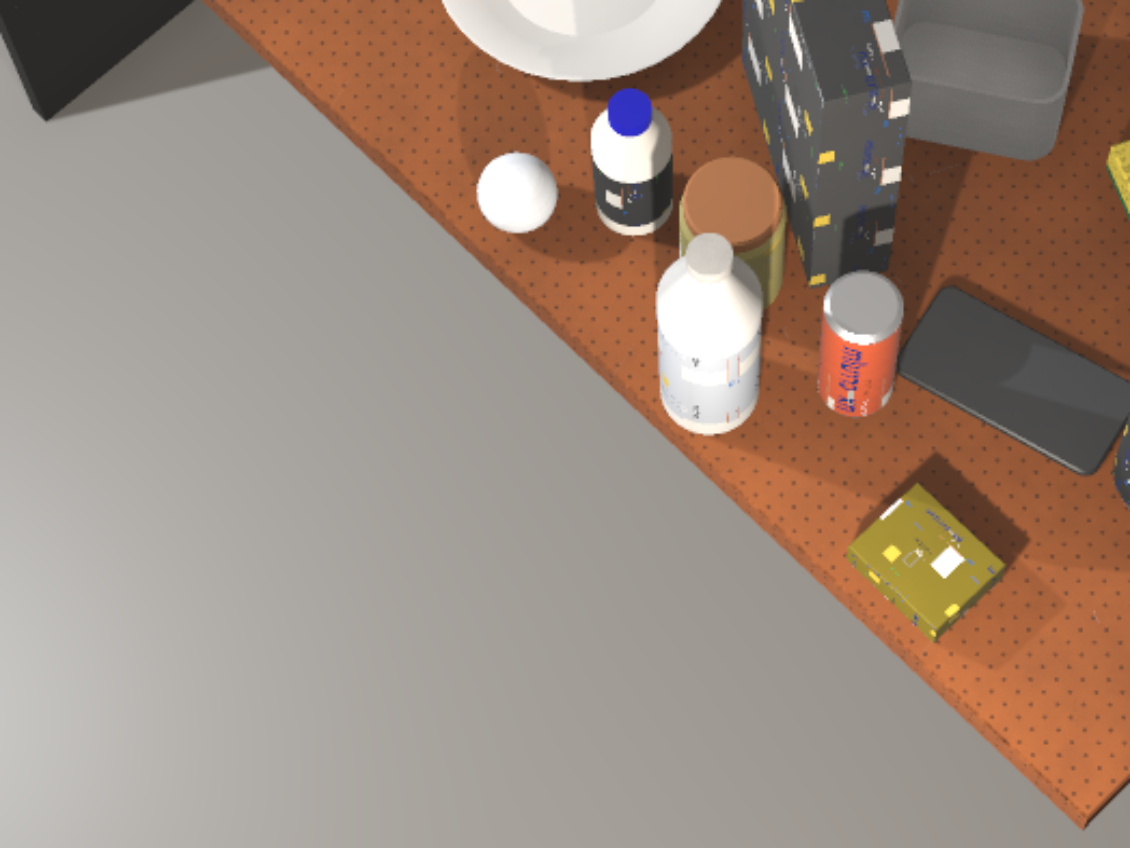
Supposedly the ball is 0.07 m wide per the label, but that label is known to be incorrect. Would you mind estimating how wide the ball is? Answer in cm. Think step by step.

Depth ≈ 216.6 cm
Edges: (488, 164), (545, 220)
Span in the image = √((545 - 488)² + (220 - 164)²) = 80 px
Focal length ≈ 3090 px
True span = depth · span in the image / focal length = 216.6 · 80 / 3090 = 5.6 cm
